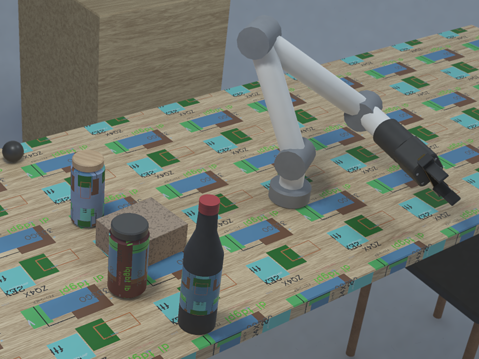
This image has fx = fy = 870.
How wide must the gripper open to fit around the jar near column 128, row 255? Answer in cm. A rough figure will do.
6 centimeters
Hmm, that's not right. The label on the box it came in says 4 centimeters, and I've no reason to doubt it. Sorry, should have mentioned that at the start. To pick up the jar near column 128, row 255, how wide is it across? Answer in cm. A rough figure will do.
4 centimeters
